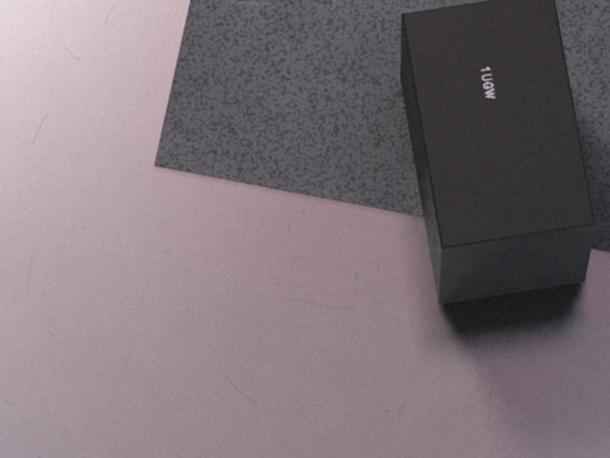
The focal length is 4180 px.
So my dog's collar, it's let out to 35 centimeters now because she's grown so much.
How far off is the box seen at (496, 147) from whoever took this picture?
The box seen at (496, 147) sits about 163 centimeters away.
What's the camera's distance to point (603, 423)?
169 centimeters or so.
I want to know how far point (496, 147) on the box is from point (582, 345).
I get 11 centimeters.
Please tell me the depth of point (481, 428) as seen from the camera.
169 centimeters, roughly.
